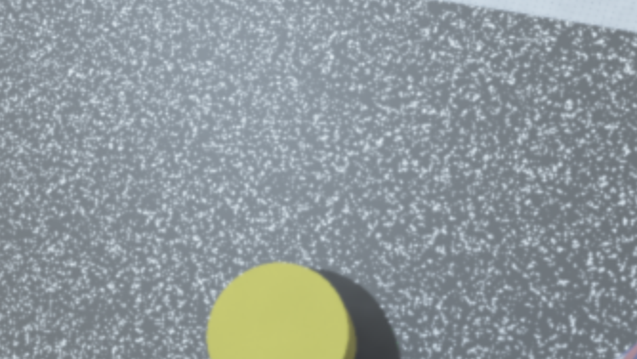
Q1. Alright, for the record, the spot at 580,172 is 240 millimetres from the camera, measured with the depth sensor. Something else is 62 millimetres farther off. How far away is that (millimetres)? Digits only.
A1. 302

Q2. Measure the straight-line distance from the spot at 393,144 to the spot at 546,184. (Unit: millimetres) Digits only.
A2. 55

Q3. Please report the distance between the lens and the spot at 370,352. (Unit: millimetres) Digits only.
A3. 149

